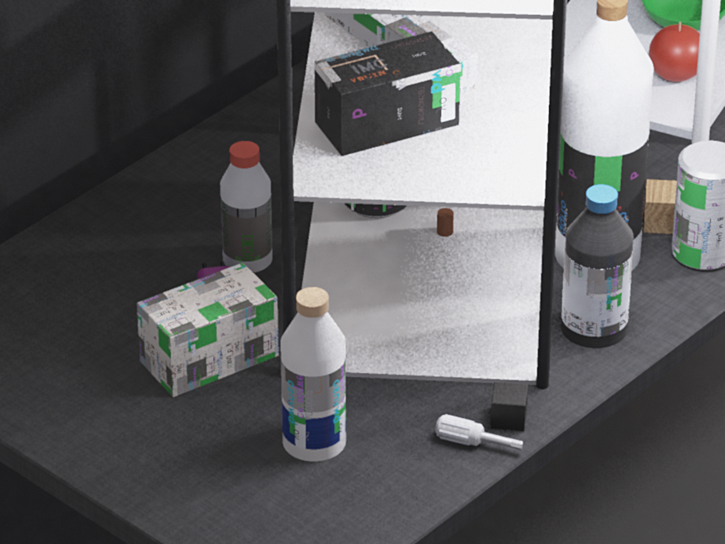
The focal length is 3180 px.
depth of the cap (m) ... 3.31
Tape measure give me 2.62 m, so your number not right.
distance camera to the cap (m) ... 2.62
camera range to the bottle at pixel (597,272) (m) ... 2.47
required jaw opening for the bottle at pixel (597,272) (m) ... 0.05
